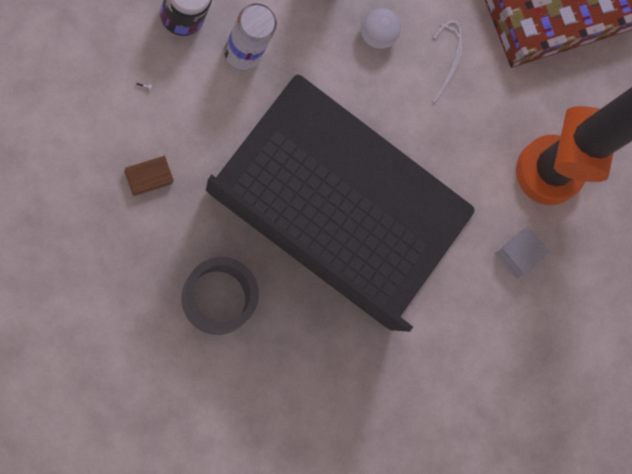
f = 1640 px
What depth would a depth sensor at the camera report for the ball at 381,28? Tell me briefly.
Somewhere near 2.29 metres.
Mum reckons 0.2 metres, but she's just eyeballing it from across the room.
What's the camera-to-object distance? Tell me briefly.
2.29 metres, roughly.
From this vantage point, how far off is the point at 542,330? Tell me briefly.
Looks like 2.3 metres.
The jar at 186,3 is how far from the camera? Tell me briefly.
About 2.19 metres.
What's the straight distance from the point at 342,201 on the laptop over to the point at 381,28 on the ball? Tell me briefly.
Straight line: 0.25 metres.
